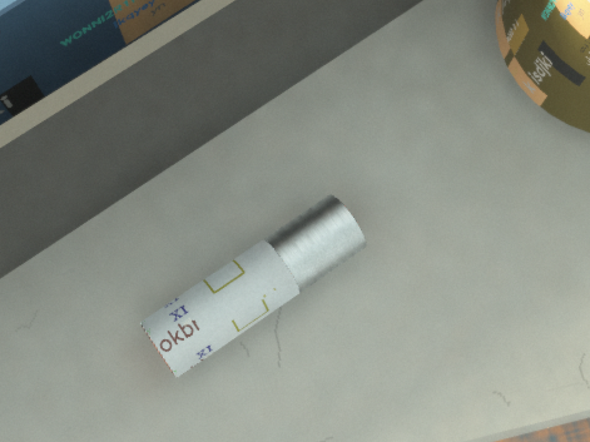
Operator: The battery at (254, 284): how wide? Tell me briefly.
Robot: Just about 1.8 centimetres.
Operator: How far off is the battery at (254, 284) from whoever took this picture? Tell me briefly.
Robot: Estimated at 26.4 centimetres.
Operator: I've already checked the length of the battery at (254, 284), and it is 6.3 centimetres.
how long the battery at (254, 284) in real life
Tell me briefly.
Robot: 6.3 centimetres, as you mentioned.
